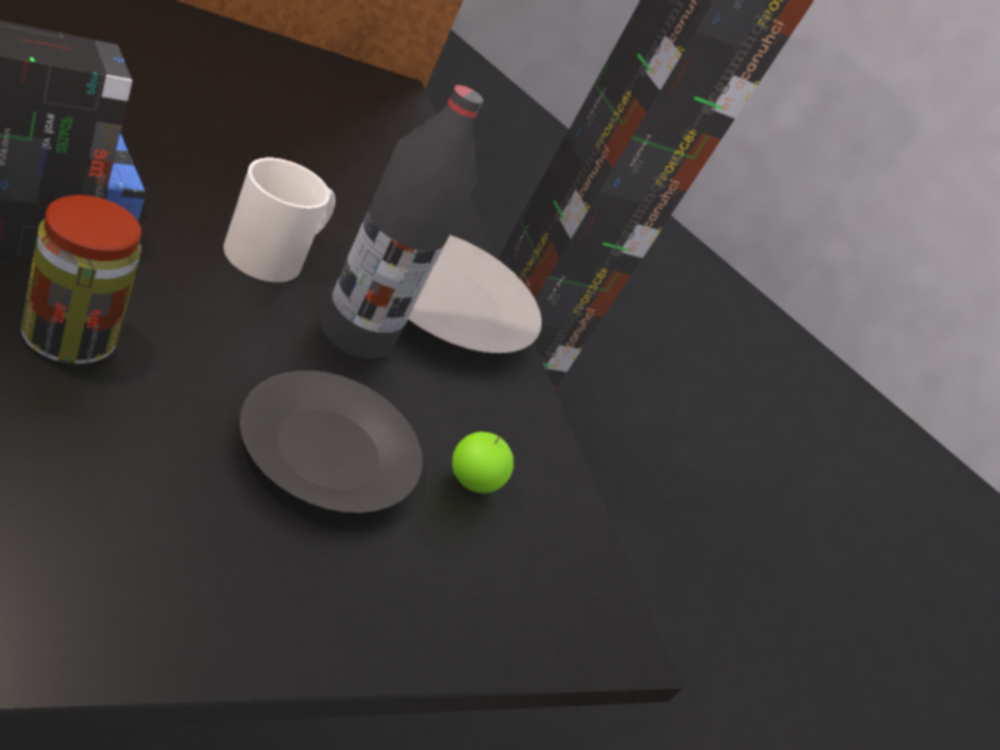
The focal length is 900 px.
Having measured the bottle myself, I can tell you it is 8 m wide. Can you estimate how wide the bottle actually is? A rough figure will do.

About 8 centimetres, going by the photo. Is 8 m a typo?

